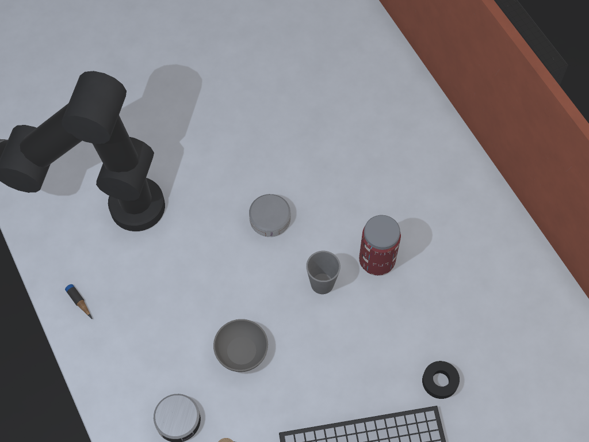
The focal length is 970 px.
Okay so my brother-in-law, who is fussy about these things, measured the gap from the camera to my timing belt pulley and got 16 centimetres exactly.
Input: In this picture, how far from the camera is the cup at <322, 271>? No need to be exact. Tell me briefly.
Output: The camera is separated from the cup at <322, 271> by 195 centimetres.
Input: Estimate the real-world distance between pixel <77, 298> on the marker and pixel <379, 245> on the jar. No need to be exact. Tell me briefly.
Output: From pixel <77, 298> on the marker to pixel <379, 245> on the jar it is 60 centimetres.
